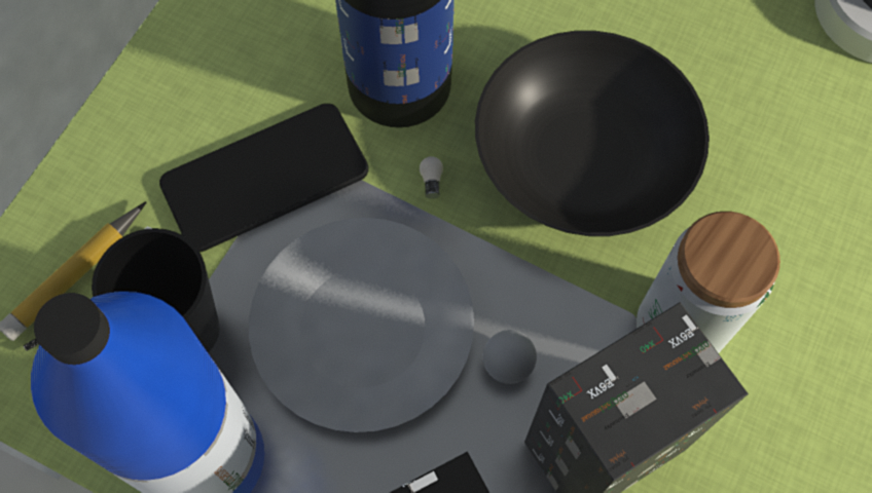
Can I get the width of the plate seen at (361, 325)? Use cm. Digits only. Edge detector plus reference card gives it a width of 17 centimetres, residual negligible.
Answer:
17
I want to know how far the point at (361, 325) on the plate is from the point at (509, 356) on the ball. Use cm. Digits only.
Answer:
12.2
